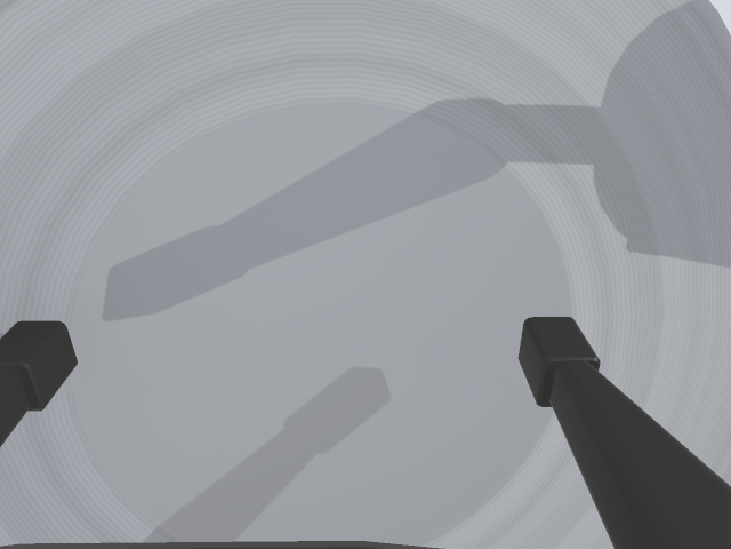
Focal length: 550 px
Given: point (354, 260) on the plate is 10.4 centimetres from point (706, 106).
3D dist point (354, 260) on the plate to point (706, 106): 10.4 centimetres
